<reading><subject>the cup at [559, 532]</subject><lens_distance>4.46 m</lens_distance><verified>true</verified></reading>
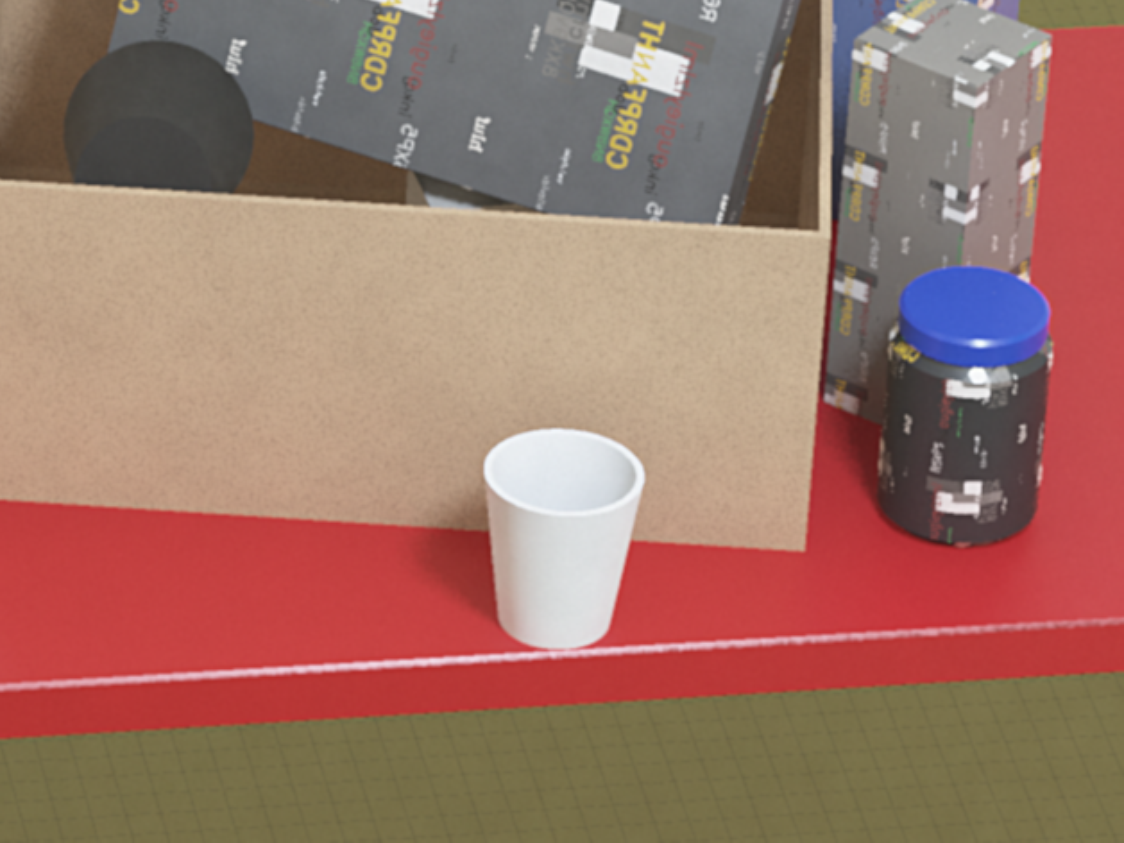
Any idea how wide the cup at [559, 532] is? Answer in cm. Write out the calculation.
Distance from the camera ≈ 446.0 cm (your figure)
Opposite edges: (491, 539), (629, 539)
Span in pixels = 629 - 491 = 138 px
Focal length ≈ 11630 px
Actual span = distance from the camera · span in pixels / focal length = 446.0 · 138 / 11630 = 5.3 cm
